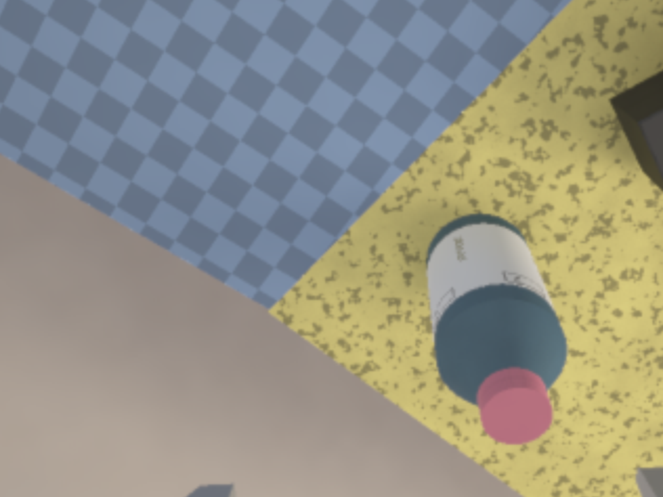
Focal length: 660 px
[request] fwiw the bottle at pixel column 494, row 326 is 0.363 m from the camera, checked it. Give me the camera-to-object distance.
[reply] 0.363 m.
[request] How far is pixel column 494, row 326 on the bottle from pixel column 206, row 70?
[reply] Approximately 0.255 m.
